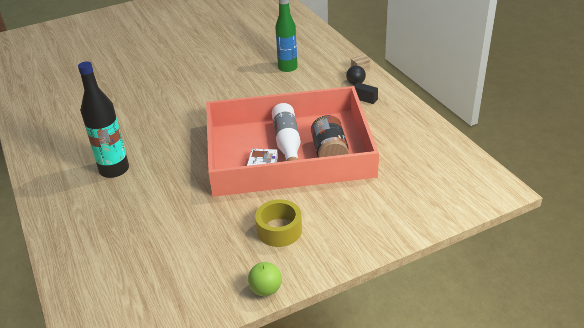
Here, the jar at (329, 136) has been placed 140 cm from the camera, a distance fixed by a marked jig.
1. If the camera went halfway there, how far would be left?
70 cm
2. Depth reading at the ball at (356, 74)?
166 cm
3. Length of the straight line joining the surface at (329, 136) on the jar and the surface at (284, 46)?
41 cm
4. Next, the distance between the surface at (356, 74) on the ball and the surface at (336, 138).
32 cm
